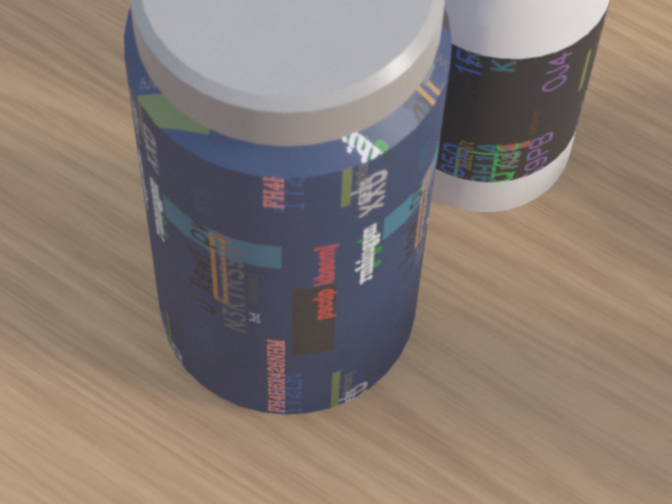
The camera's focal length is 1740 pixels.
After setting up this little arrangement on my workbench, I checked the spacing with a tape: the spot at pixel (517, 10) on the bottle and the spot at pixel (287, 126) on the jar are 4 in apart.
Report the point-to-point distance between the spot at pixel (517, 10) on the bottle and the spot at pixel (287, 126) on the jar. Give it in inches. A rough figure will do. 4 in.
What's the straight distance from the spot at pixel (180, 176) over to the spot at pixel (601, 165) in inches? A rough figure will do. 7 in.
